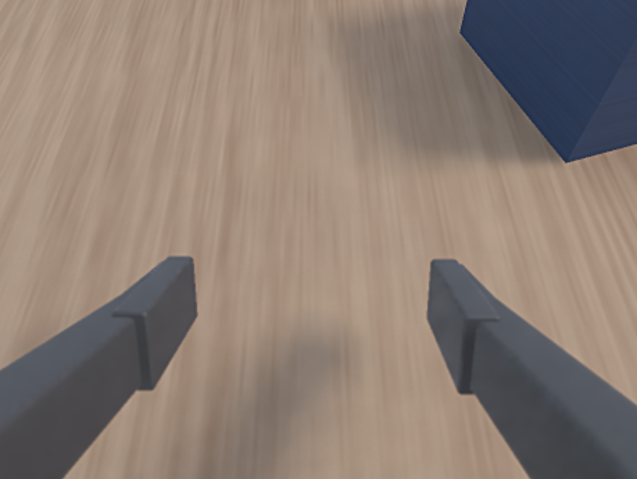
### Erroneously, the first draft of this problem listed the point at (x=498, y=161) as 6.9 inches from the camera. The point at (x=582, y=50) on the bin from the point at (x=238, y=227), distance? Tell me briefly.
Straight line: 5.9 inches.

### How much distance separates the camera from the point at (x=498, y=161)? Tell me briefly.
Somewhere near 8.3 inches.

